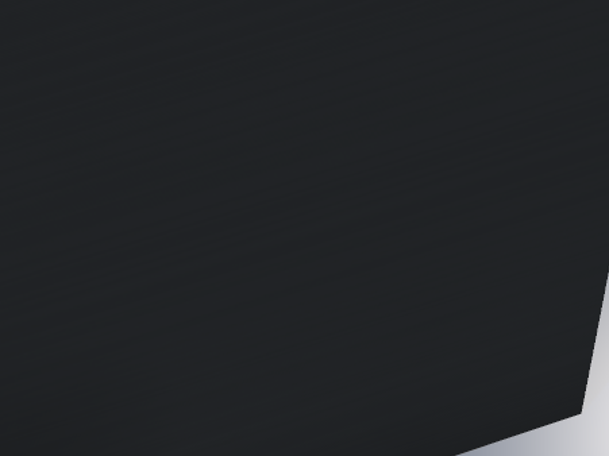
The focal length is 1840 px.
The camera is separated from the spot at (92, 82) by 22.6 cm.
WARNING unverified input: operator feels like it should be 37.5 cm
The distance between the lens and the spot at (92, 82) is 22.6 cm.
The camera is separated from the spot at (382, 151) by 25.9 cm.
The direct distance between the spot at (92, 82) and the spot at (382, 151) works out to 5 cm.
